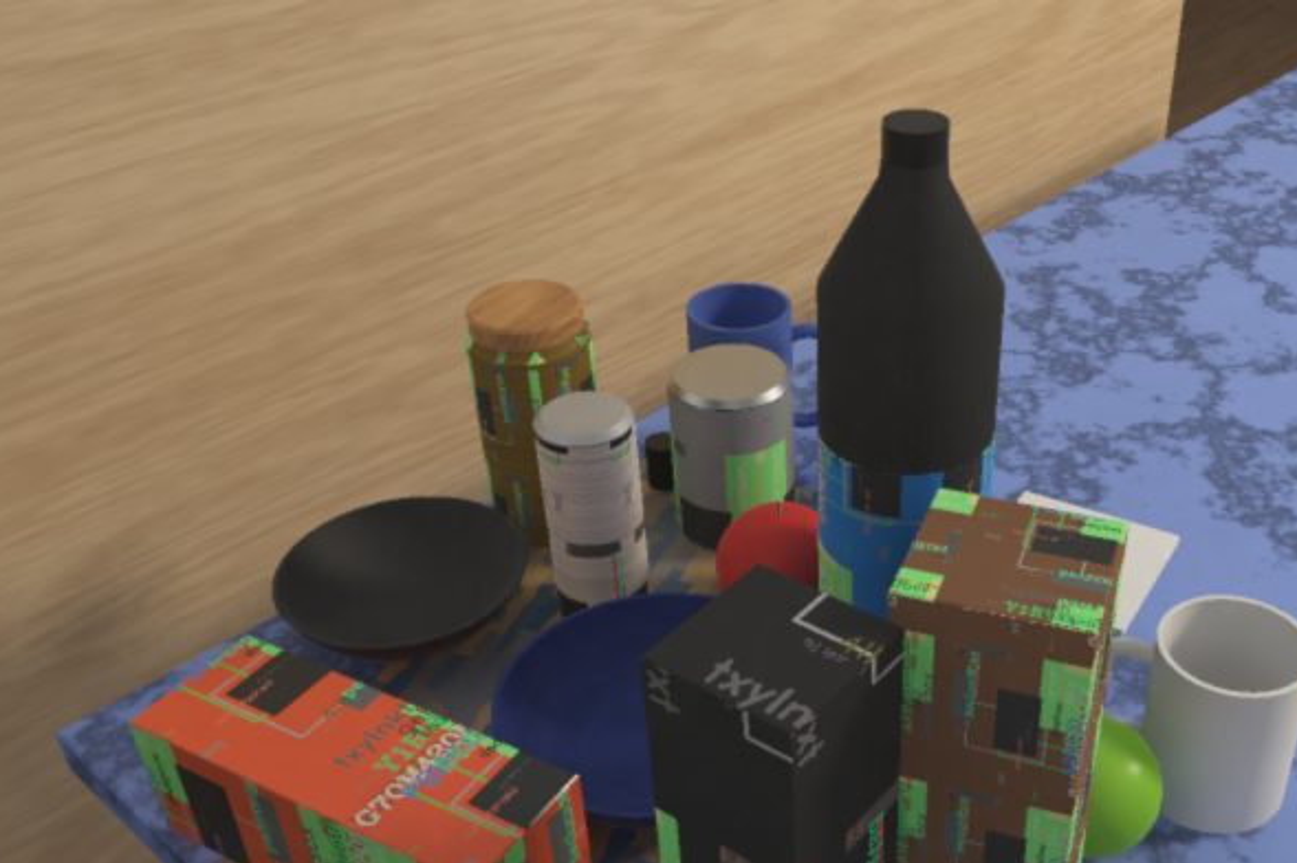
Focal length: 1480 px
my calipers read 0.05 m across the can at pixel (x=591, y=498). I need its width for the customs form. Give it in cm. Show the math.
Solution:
Real size ~ 5.0 cm (given)
There's nothing to calculate: the width is 5.0 cm.
